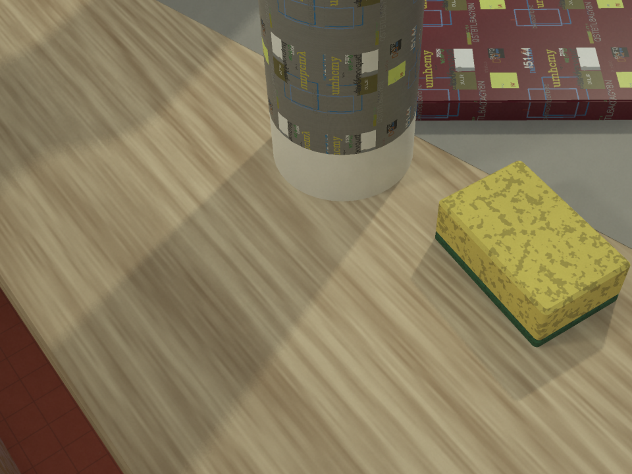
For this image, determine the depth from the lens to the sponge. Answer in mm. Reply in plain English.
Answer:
Maybe 471 mm.
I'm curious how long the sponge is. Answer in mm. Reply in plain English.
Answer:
I'd put the sponge at 95 mm.
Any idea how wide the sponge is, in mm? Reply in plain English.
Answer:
Close to 65 mm.
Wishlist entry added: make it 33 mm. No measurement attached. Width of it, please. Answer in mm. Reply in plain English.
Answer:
It measures about 65 mm.
